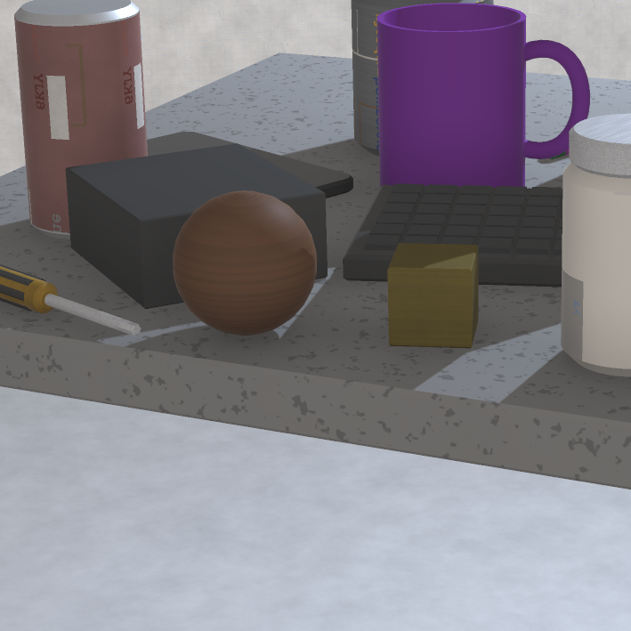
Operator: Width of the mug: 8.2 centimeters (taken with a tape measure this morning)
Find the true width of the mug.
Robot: 8.2 centimeters
